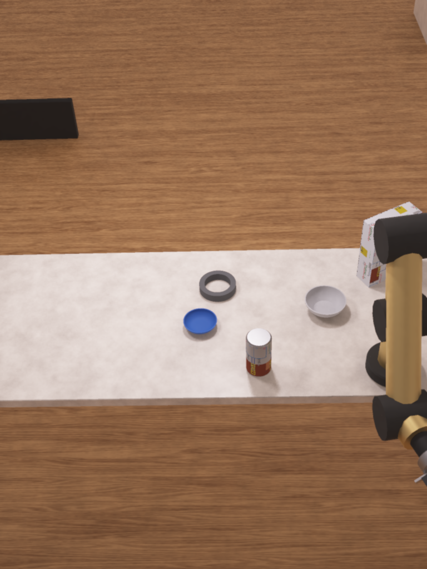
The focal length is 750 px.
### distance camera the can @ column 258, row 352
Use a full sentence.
The distance from the camera to the can @ column 258, row 352 is 1.88 m.

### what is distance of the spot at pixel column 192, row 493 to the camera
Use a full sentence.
The distance between the lens and the spot at pixel column 192, row 493 is 2.41 m.

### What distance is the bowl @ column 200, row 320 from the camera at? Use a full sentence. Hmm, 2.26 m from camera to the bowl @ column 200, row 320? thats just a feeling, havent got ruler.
The z-distance from the camera to the bowl @ column 200, row 320 is 2.09 m.

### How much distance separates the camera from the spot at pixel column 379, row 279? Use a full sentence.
The camera depth at the spot at pixel column 379, row 279 is 2.17 m.

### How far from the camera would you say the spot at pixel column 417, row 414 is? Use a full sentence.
The spot at pixel column 417, row 414 is at a depth of 1.69 m.

